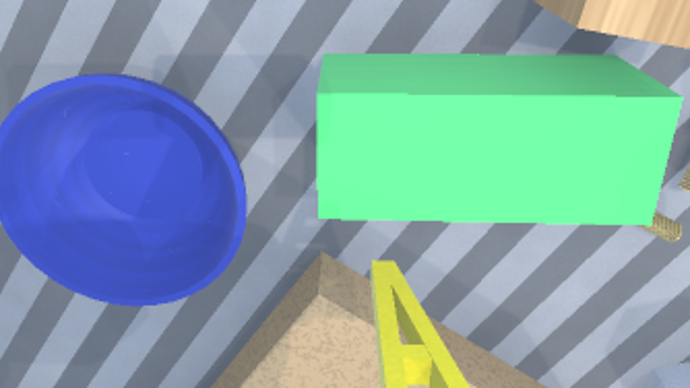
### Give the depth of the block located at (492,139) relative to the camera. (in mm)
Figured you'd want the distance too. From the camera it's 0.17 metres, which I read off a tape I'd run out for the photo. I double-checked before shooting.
That's given as 170 mm.

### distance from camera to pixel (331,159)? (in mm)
That's 173 mm.

